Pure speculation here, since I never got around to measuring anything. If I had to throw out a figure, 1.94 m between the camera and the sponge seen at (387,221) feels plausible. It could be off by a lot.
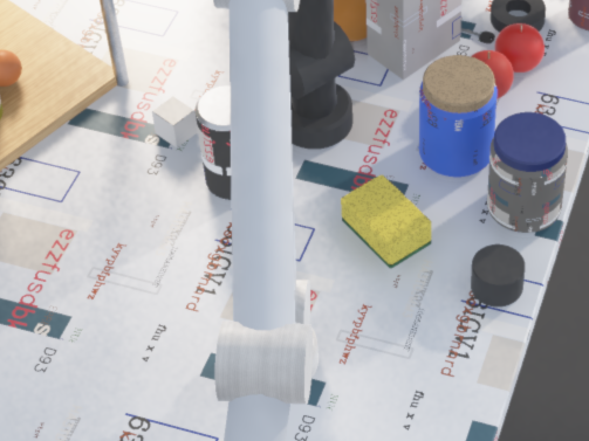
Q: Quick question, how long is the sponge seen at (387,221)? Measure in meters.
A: It's about 0.1 m long.
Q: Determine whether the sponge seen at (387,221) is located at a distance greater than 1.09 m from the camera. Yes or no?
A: yes
